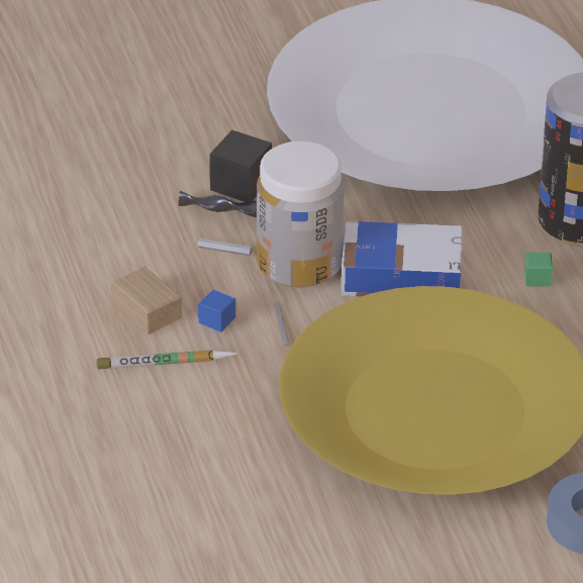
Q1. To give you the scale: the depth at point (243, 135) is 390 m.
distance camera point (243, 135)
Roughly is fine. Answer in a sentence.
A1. I think there's been a mix-up: it looks like 2.5 m, not 390 m.

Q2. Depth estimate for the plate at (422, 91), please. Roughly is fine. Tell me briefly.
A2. 2.6 m.

